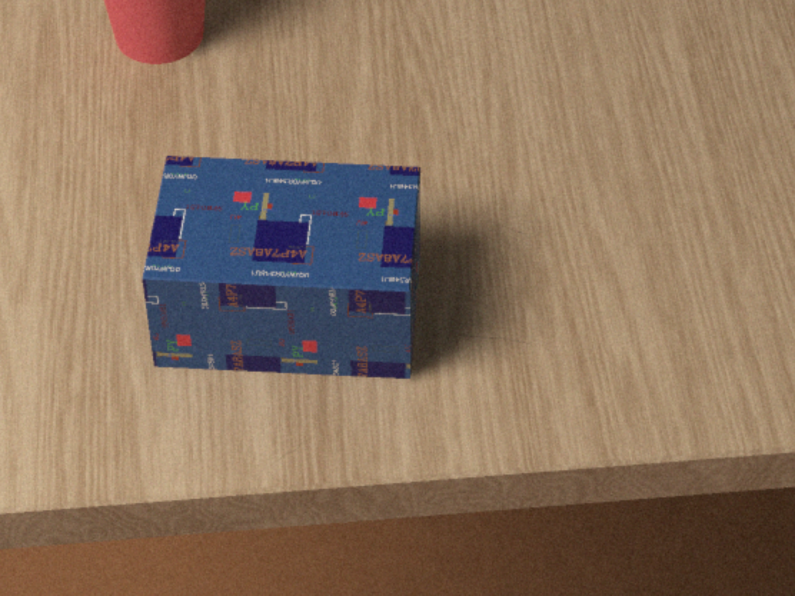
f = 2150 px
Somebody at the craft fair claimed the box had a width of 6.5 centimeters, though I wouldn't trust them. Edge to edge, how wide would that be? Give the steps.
Distance from the camera ≈ 93.4 cm
Opposite edges: (146, 260), (418, 273)
Apparent size = √((418 - 146)² + (273 - 260)²) = 272 px
Physical size = distance from the camera · apparent size / focal length = 93.4 · 272 / 2150 = 11.8 cm
